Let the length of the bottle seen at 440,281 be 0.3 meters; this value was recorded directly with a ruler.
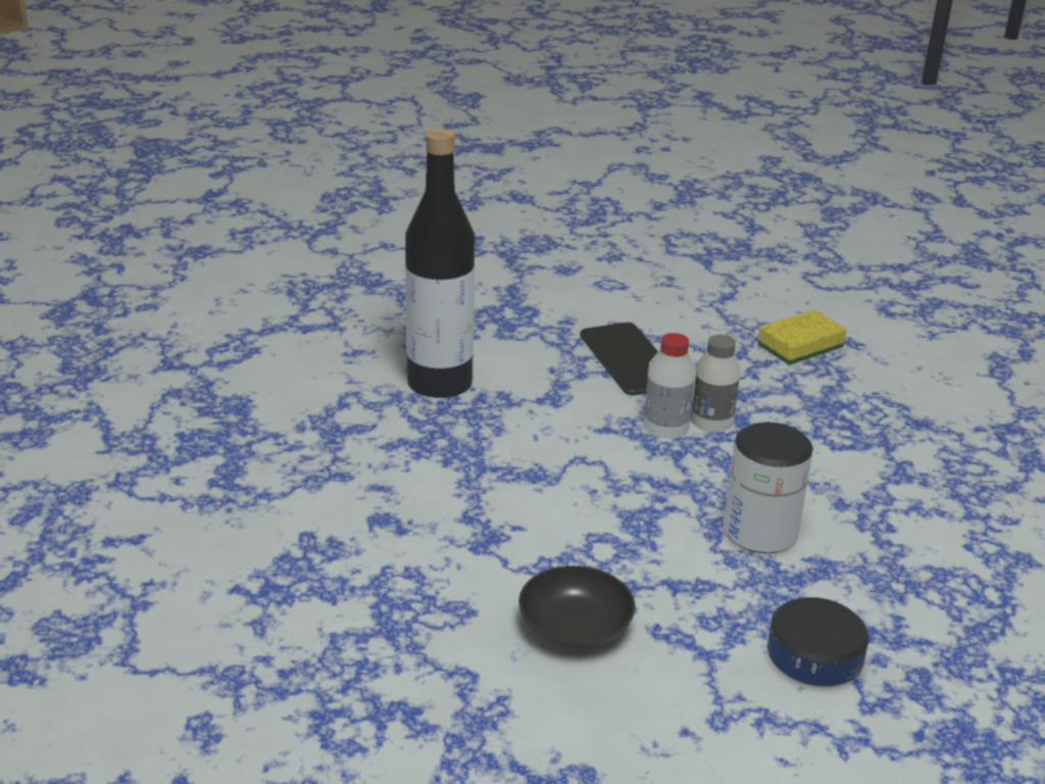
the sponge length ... 0.1 meters.
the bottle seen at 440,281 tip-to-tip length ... 0.3 meters.
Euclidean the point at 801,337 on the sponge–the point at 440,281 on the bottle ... 0.5 meters.
